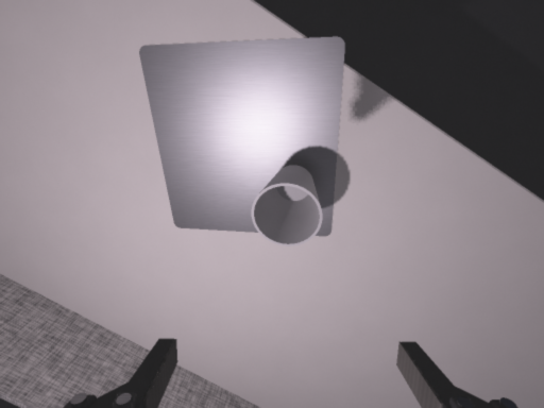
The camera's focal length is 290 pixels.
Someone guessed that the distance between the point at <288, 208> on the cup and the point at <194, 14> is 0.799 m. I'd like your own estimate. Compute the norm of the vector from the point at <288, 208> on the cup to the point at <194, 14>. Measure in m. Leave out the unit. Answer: 0.26
